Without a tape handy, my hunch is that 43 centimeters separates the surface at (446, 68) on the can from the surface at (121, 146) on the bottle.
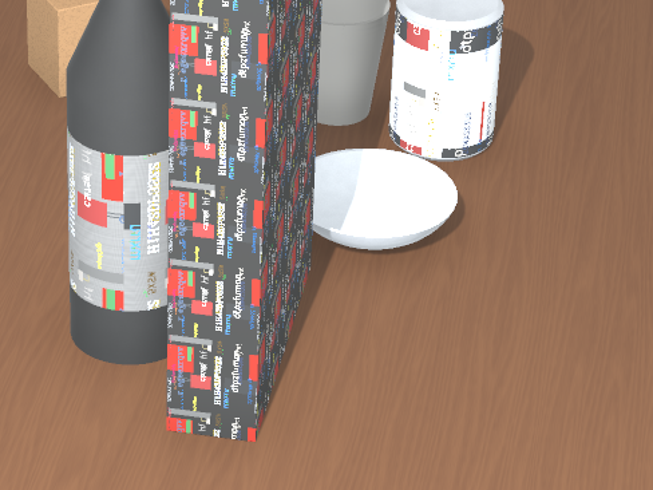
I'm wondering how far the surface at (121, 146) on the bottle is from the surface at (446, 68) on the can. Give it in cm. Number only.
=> 34
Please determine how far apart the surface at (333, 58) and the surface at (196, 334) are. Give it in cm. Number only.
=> 38
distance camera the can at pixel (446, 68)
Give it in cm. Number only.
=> 183
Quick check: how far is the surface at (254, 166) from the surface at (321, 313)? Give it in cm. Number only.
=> 24
